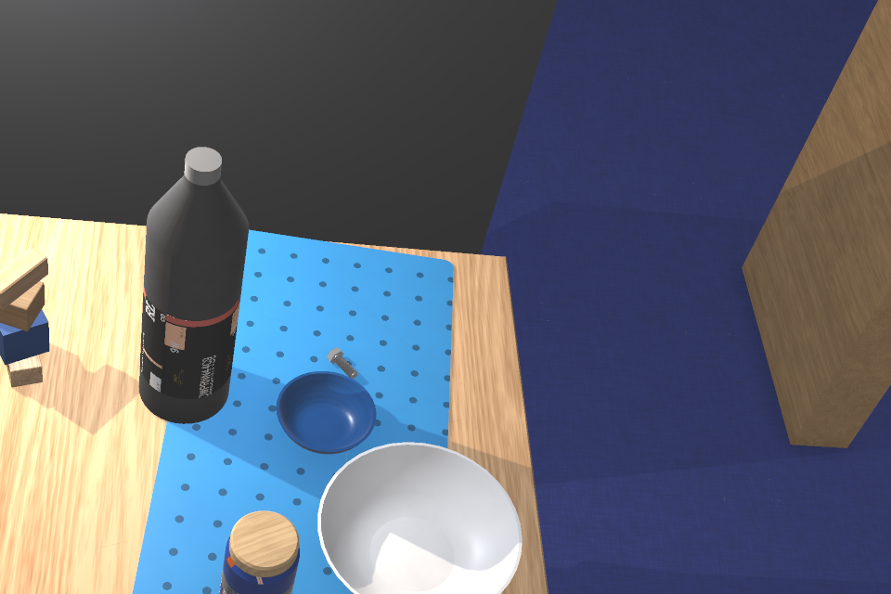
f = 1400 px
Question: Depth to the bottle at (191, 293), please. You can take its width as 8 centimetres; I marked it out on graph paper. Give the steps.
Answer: Real size = 8.0 cm (your figure)
Edge pixels: (144, 280), (240, 289)
Size in pixels = √((240 − 144)² + (289 − 280)²) = 96 px
Depth = focal length × real size / size in pixels = 1400 × 8.0 / 96 = 116.7 cm
